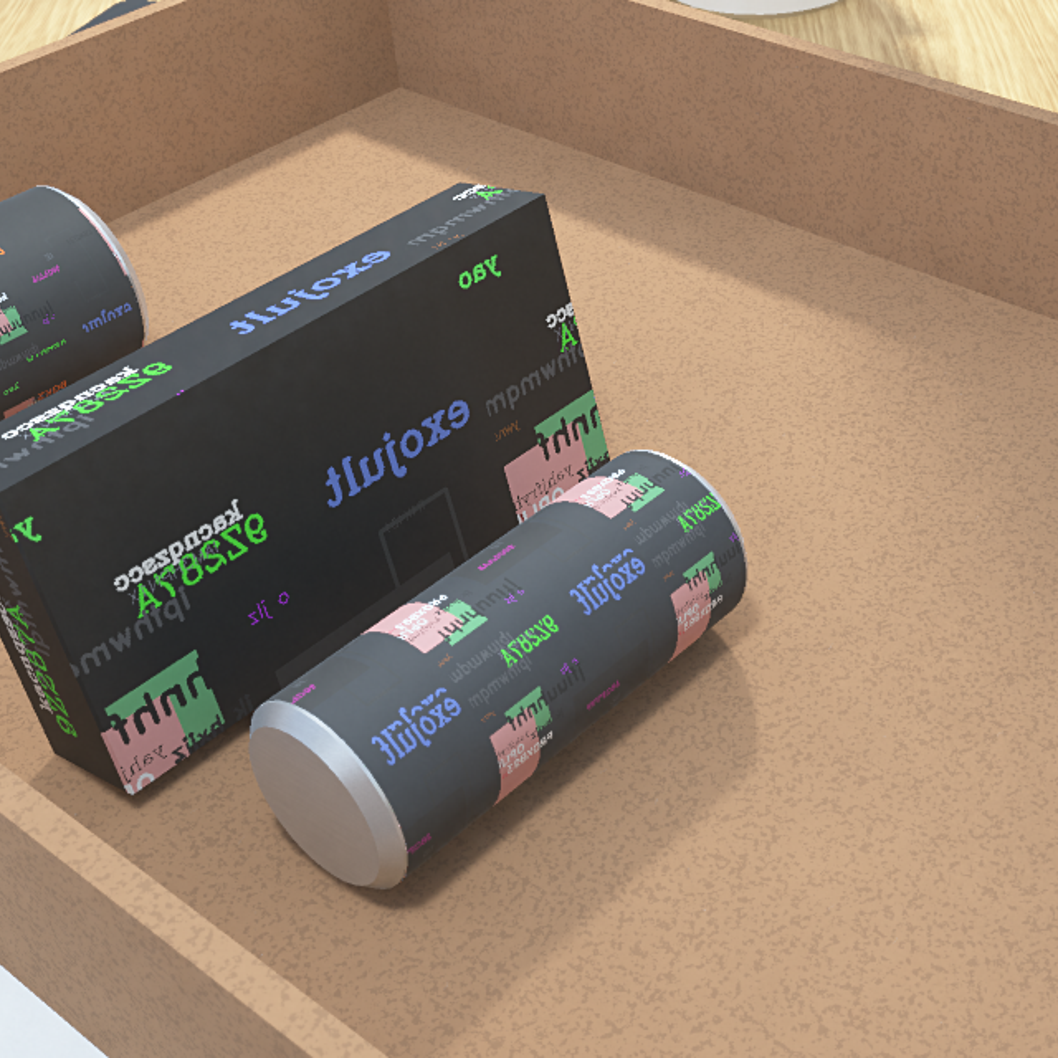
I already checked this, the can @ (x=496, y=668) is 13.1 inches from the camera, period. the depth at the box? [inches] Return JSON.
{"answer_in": 14.3}
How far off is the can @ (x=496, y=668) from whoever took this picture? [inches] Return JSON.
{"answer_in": 13.1}
